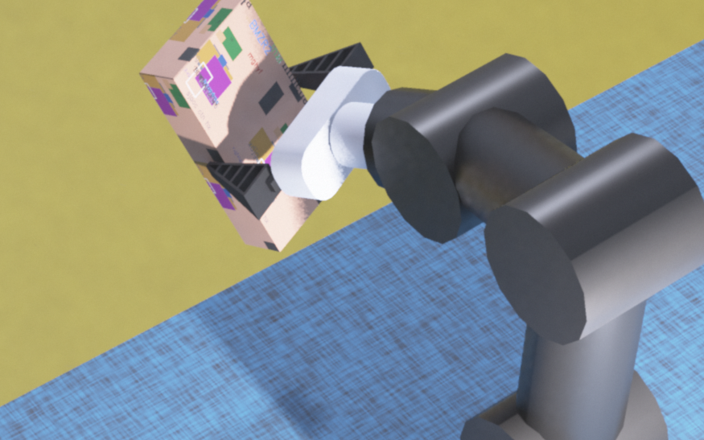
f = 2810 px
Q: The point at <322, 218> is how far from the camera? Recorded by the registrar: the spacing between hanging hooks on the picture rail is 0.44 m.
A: 3.33 m
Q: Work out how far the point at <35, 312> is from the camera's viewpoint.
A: 3.22 m
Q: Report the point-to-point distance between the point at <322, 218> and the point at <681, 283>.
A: 1.09 m
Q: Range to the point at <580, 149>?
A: 2.4 m
